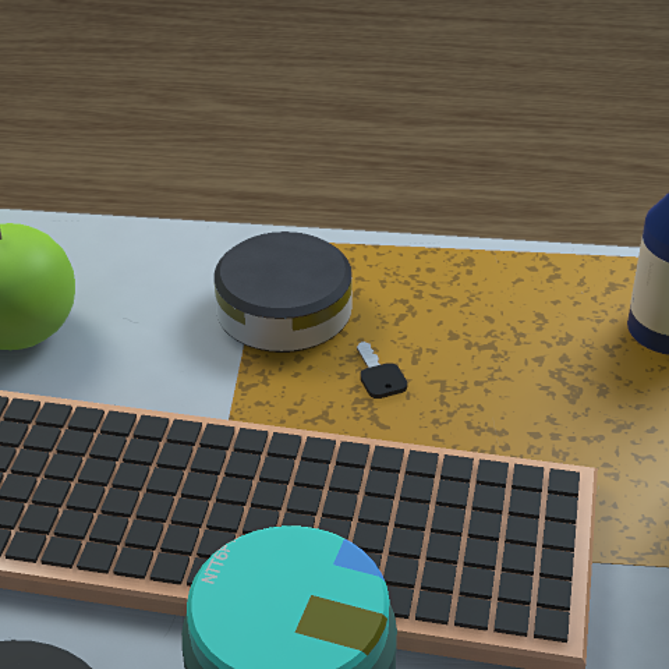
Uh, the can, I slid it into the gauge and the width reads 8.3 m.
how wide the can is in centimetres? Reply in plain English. That 8.3 m doesn't fit this picture. I'd estimate 8.3 cm.
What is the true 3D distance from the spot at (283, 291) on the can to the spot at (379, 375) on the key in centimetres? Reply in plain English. Roughly 7.7 cm.
